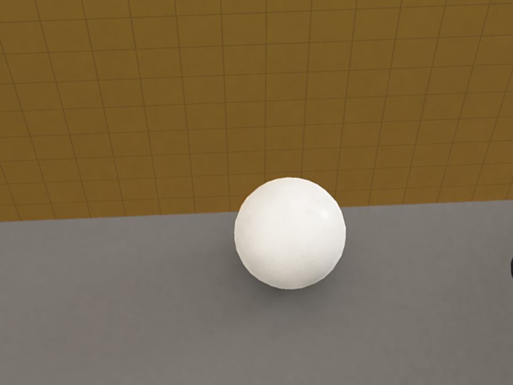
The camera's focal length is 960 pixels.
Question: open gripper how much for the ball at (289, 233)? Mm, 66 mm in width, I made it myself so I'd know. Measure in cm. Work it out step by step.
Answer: Physical span = 6.6 cm (from the question)
There's nothing to calculate: the width is 6.6 cm.
